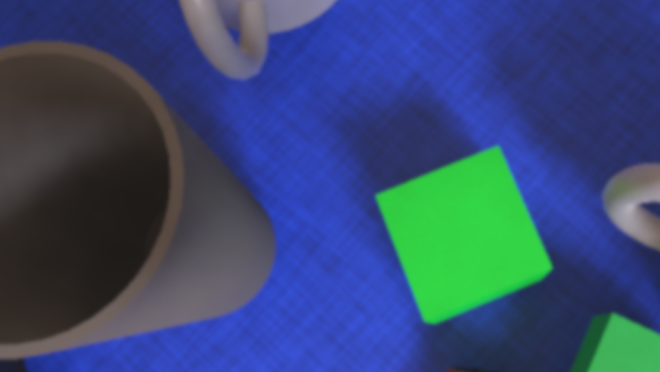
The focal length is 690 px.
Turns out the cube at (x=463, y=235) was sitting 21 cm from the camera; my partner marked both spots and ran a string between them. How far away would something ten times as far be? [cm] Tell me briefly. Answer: Going by the figure you gave, it's 210 cm.
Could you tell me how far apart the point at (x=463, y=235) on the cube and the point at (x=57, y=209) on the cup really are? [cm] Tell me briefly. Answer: 12 cm
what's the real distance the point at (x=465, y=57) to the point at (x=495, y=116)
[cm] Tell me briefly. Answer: Straight line: 3 cm.
